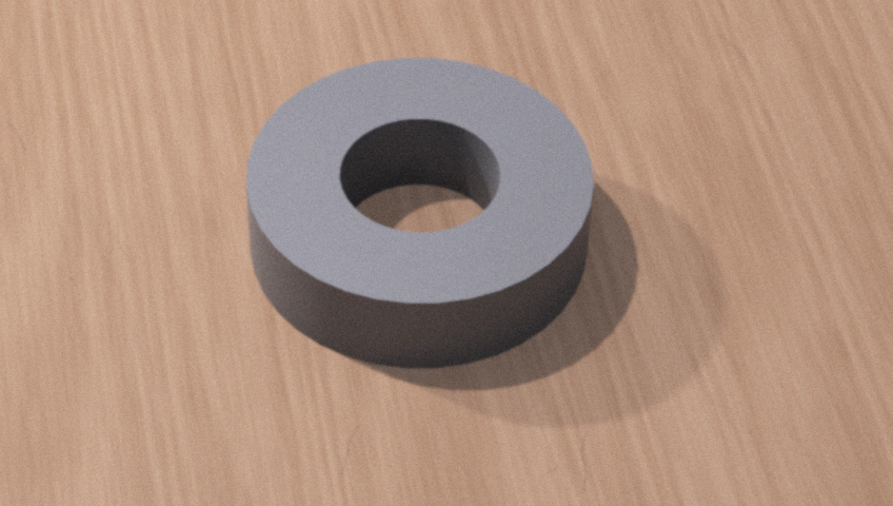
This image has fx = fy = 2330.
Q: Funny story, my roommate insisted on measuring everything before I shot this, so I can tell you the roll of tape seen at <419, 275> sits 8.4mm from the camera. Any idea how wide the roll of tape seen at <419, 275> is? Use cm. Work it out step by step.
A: 8.4mm can't be right, so I'll go by the picture.
Distance ≈ 45.6 cm
Edges: (247, 213), (590, 213)
Size in the image = 590 - 247 = 343 px
Real size = distance * size in the image / focal length = 45.6 * 343 / 2330 = 6.7 cm
